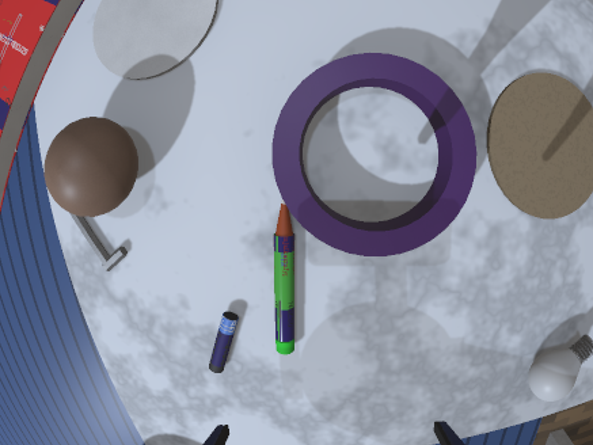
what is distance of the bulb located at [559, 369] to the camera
0.173 m
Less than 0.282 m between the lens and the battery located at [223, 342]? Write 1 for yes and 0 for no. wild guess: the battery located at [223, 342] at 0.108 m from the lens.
1
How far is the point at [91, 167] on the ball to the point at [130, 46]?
0.086 m
